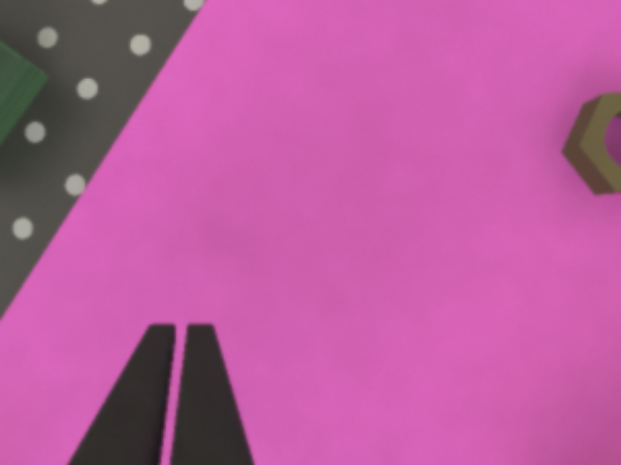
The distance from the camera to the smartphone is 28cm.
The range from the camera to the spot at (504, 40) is 14.6cm.
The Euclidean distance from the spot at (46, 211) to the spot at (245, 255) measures 4.8cm.
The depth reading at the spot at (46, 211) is 14.8cm.
